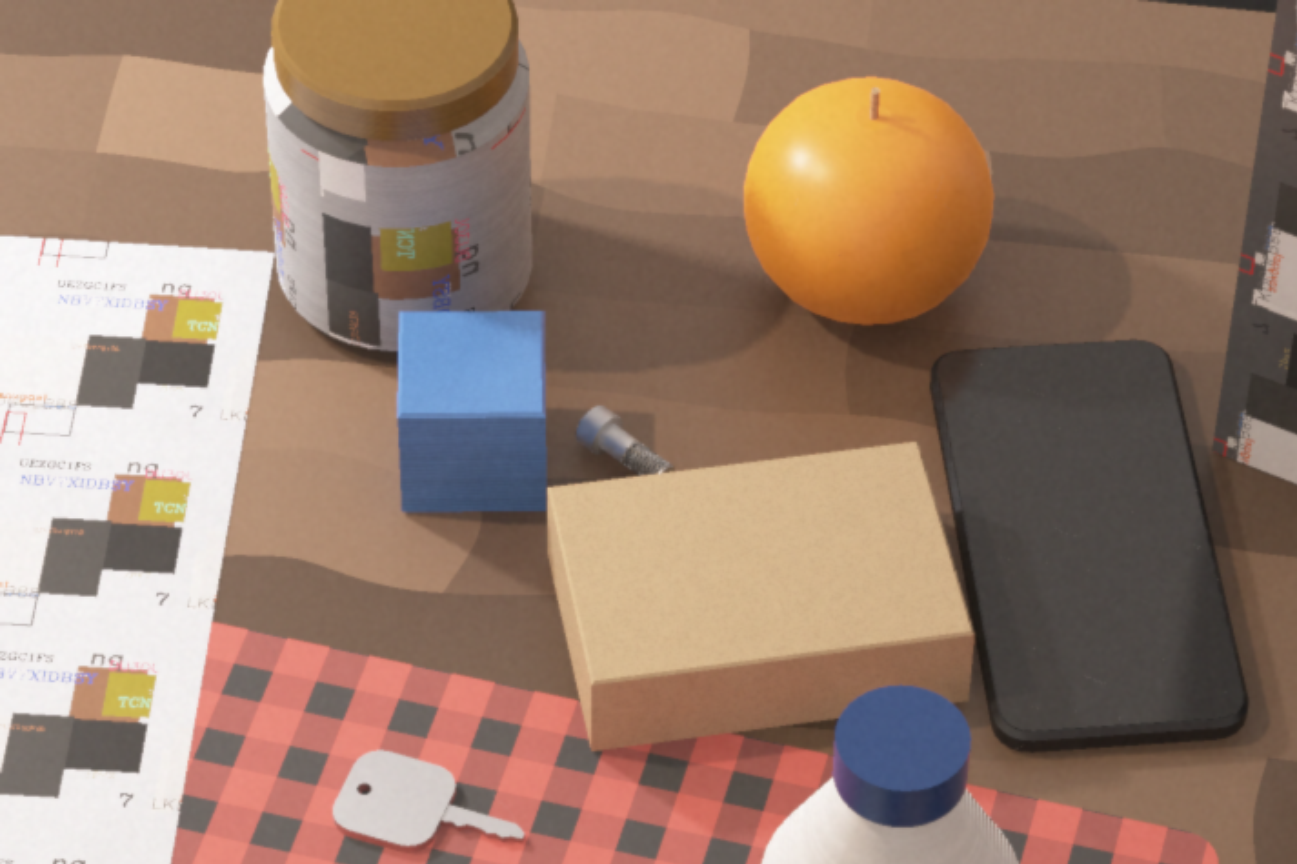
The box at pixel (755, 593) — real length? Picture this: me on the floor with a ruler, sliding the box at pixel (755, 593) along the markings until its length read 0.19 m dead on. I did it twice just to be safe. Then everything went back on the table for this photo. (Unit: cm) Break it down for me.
True size ≈ 19.0 cm (from the question)
No estimate is needed, so the answer is 19.0 cm.
